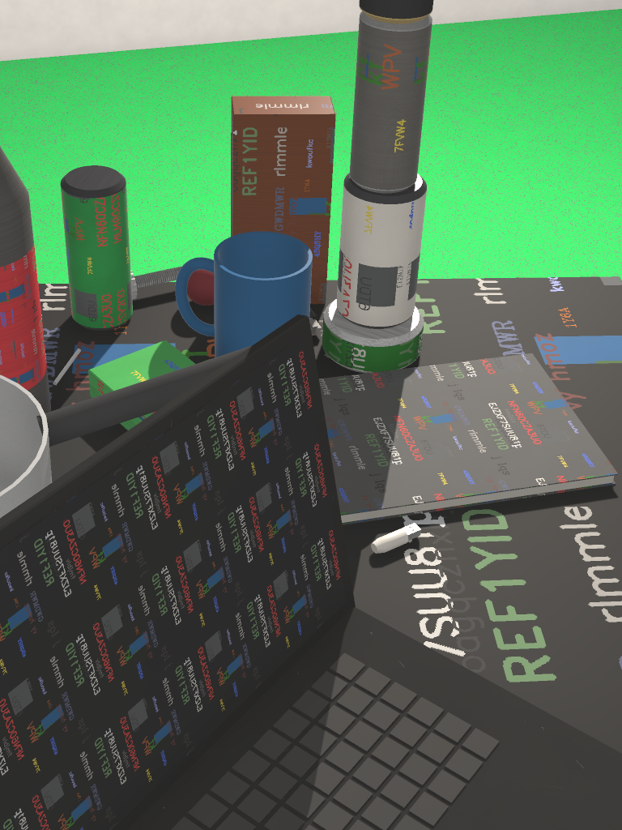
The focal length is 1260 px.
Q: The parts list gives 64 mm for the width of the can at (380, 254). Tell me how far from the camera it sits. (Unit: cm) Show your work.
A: Actual size = 6.4 cm (your figure)
Opposite edges: (340, 247), (419, 252)
Size in the image = √((419 - 340)² + (252 - 247)²) = 79 px
Depth = focal length × actual size / size in the image = 1260 × 6.4 / 79 = 102.1 cm
